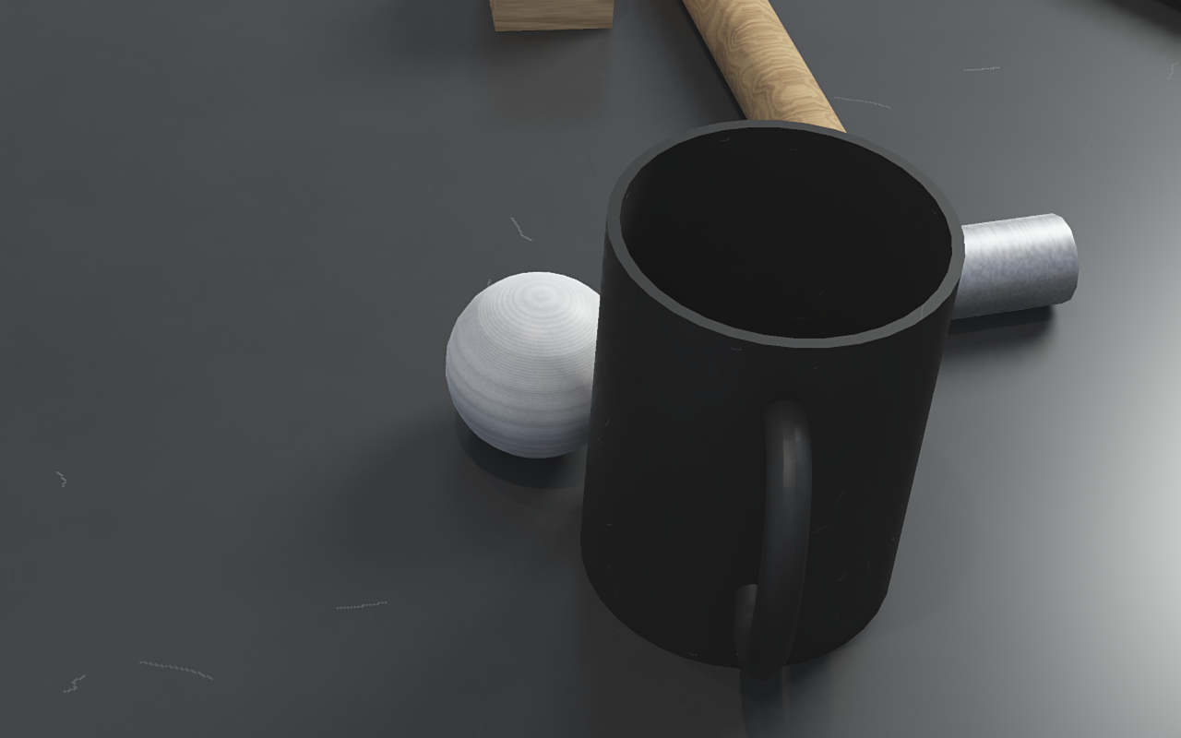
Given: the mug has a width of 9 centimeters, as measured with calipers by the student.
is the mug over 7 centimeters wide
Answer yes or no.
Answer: Yes.
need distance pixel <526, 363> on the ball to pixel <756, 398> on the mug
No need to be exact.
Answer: ~11 centimeters.
